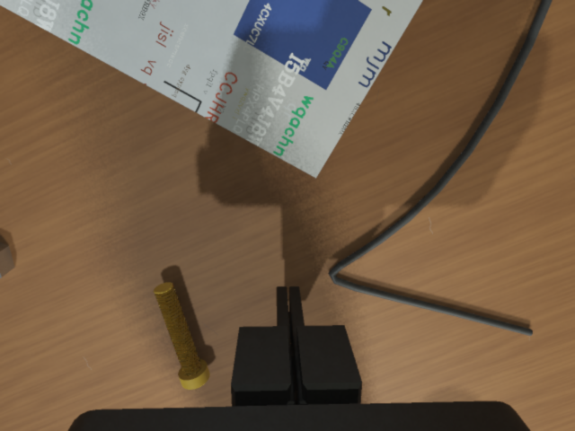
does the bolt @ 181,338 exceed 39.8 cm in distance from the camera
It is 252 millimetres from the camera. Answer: No.
